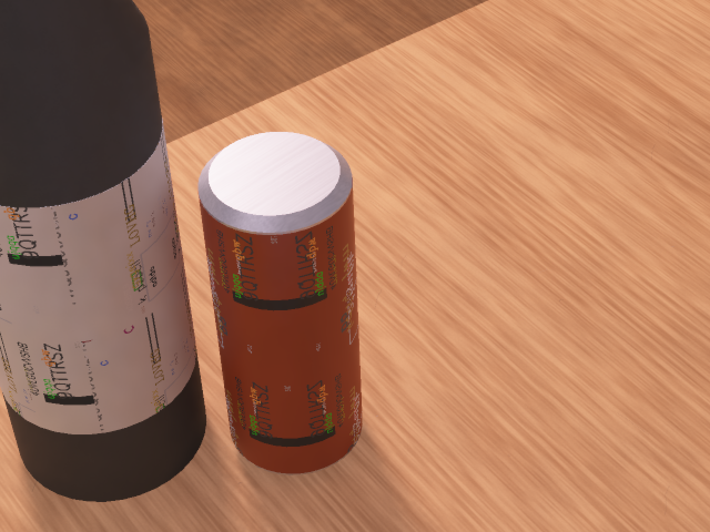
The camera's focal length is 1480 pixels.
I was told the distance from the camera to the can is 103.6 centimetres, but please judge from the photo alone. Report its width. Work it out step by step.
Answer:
Depth ≈ 53.3 cm
Edges: (214, 307), (356, 299)
Size in the image = √((356 − 214)² + (307 − 299)²) = 142 px
Real size = depth × size in the image / focal length = 53.3 × 142 / 1480 = 5.1 cm
